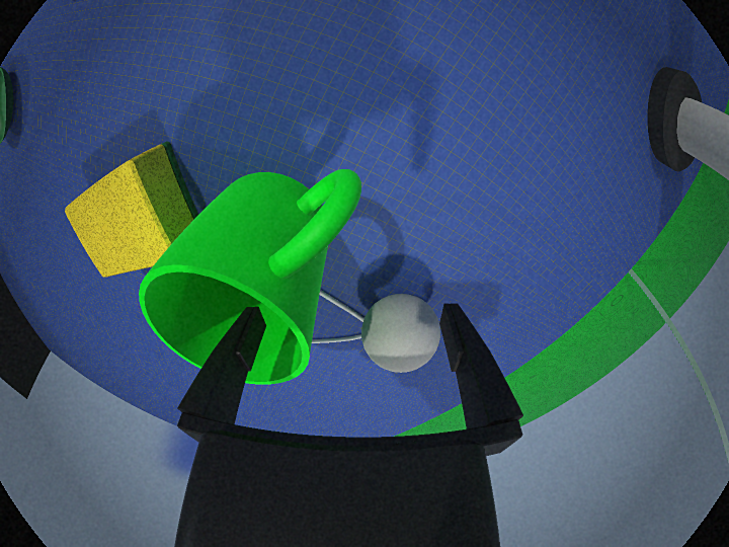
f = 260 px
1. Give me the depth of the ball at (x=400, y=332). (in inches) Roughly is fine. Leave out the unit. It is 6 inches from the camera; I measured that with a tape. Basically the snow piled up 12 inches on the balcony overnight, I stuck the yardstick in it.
6
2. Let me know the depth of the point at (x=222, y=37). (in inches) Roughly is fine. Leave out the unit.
3
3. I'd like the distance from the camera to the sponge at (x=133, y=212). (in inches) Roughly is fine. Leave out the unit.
4
